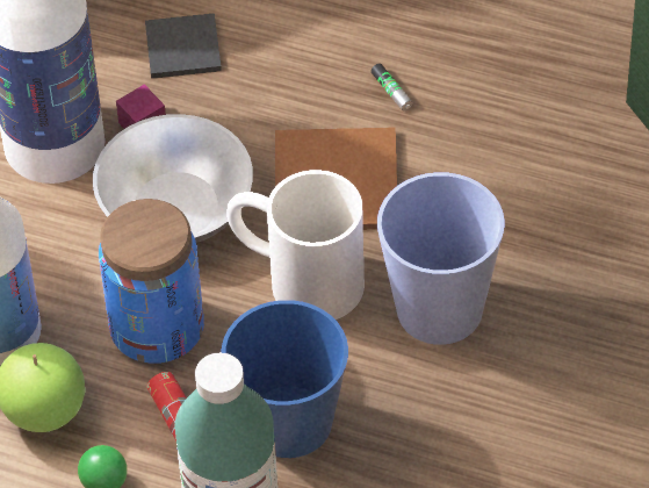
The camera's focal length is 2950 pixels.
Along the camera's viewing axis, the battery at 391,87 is 7.3 feet out.
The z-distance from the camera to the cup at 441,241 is 6.9 feet.
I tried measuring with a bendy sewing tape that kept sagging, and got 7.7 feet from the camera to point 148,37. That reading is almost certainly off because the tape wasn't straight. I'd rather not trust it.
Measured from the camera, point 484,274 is 6.7 feet away.
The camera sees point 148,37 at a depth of 7.4 feet.
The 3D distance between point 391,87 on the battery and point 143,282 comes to 1 foot.
